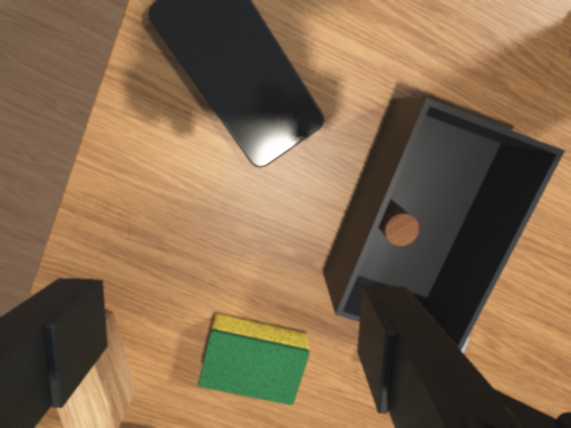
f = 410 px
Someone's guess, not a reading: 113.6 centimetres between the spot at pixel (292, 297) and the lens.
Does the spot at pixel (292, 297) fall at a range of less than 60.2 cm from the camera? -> yes
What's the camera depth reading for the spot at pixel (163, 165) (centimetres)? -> 32.9
